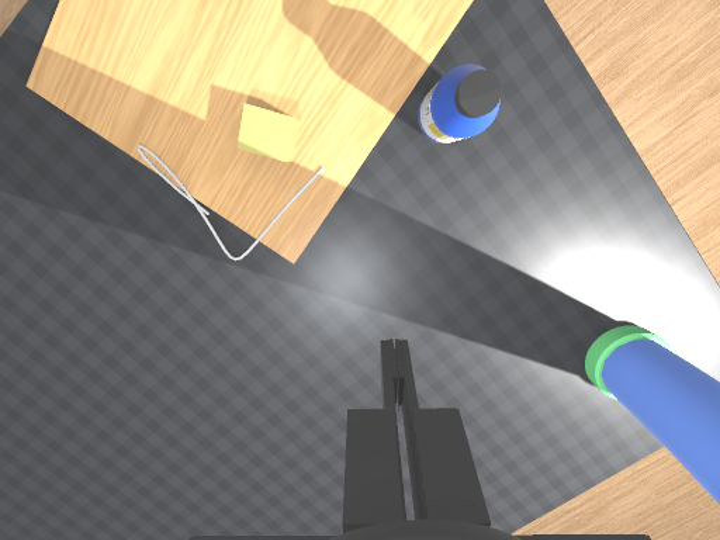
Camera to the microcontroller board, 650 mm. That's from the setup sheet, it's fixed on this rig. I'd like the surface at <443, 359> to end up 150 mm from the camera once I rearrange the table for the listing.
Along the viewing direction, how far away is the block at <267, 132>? 339 mm
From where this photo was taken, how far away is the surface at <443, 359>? 440 mm
